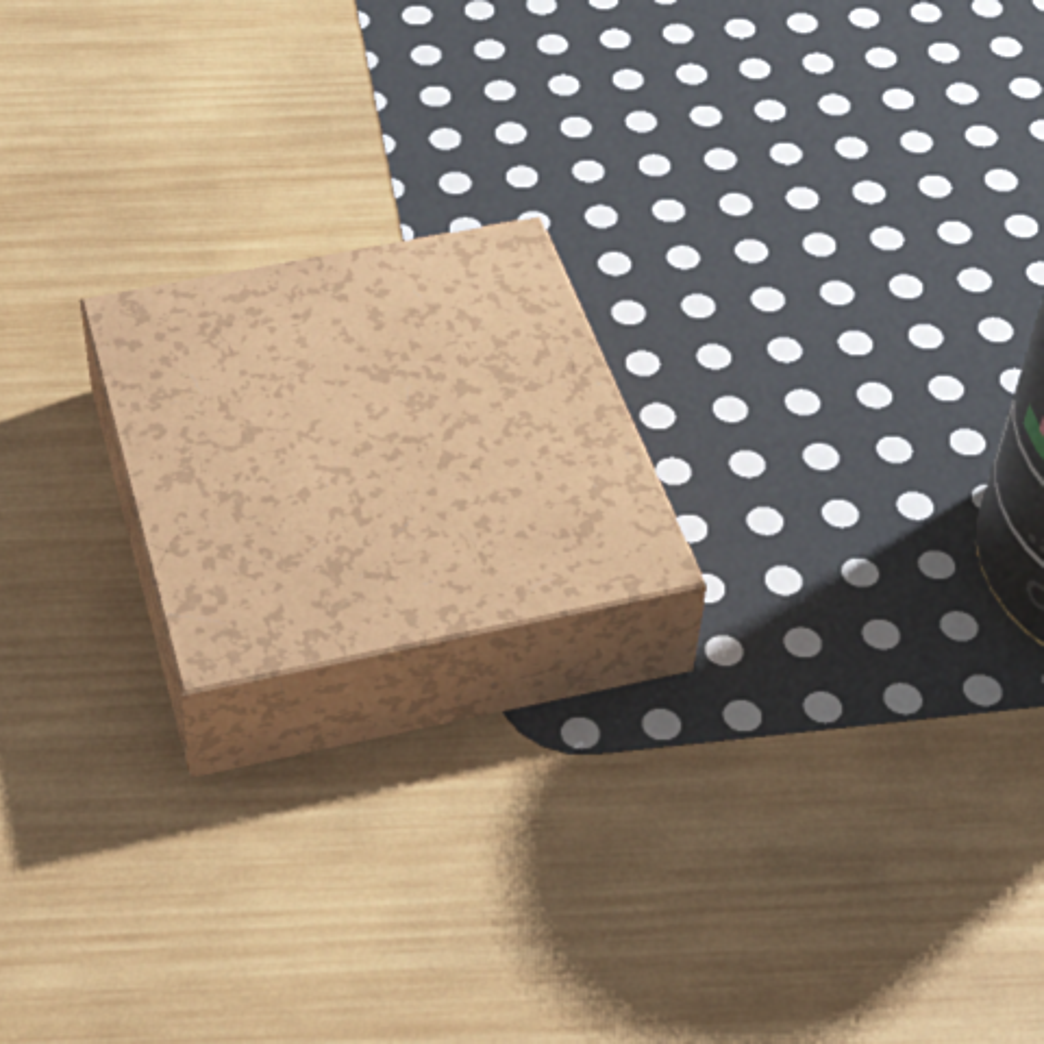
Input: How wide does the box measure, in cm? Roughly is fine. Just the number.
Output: 11
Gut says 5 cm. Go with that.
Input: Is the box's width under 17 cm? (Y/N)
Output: Y
